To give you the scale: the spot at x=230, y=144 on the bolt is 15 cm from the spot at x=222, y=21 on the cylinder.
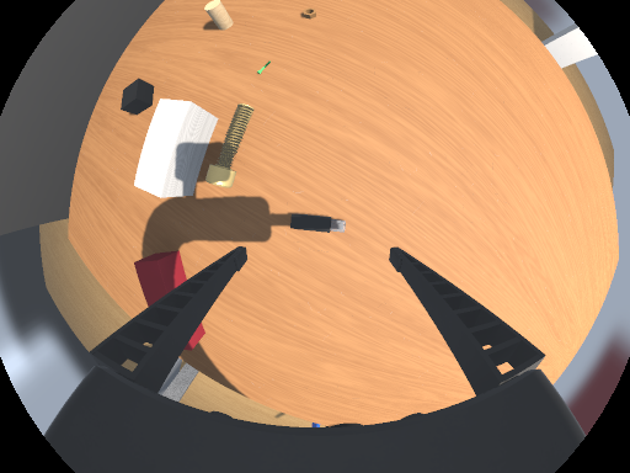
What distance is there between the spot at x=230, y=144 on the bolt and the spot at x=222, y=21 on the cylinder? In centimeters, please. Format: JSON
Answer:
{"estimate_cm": 15}
